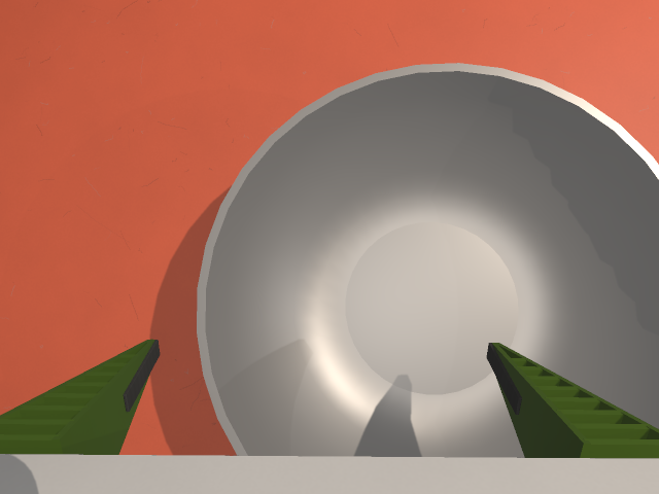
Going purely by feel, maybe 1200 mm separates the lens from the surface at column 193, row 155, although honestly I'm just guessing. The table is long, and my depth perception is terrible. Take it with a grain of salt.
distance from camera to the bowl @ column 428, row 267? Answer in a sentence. Measured from the camera, the bowl @ column 428, row 267 is 203 mm away.
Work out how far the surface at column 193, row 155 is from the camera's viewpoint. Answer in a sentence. The depth of the surface at column 193, row 155 is 219 mm.
